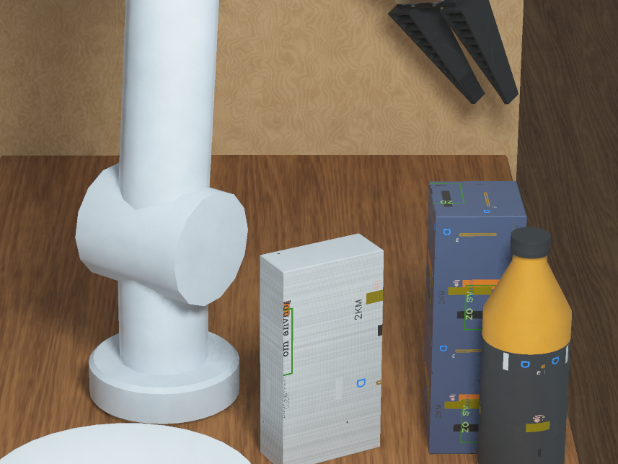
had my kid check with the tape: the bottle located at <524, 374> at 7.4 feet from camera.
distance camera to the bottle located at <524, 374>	7.4 feet.
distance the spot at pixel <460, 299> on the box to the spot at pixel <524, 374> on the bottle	0.3 feet.
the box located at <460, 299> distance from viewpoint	7.6 feet.
